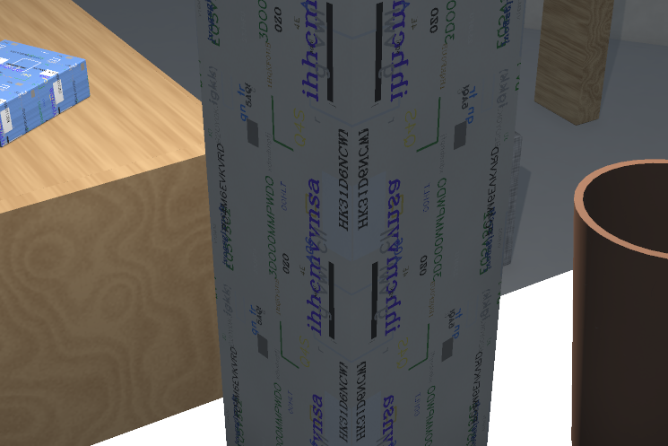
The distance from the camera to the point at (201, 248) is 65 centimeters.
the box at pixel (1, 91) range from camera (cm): 63.6
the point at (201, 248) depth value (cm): 65
